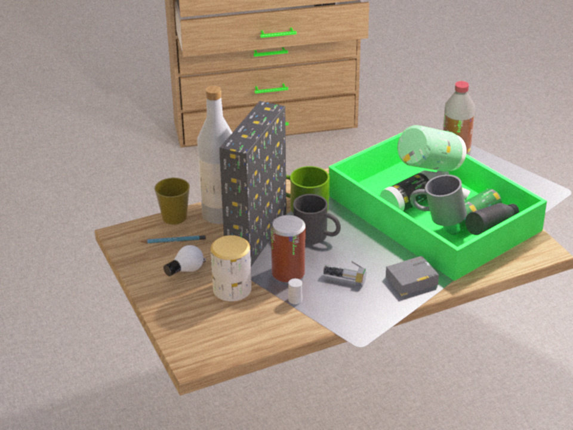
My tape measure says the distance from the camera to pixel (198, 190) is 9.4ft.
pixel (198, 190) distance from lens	9.4ft
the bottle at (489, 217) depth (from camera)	5.9ft
